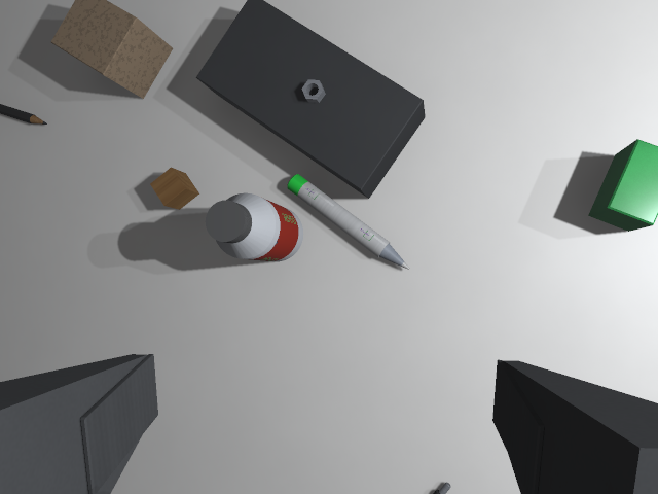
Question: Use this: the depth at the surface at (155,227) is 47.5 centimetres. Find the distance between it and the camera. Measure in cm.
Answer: 47.5 centimetres

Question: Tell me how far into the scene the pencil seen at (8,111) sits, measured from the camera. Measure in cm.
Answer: ~51.3 centimetres

